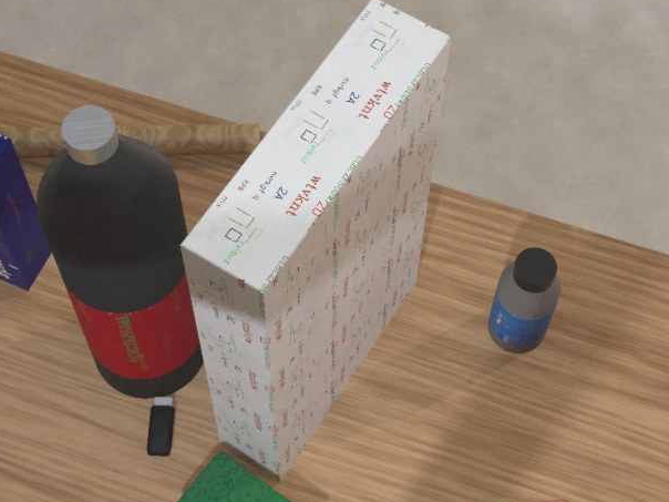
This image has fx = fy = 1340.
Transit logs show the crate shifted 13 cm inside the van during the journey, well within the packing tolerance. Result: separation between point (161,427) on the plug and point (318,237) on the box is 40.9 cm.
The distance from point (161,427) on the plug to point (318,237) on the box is 40.9 cm.
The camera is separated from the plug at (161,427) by 129 cm.
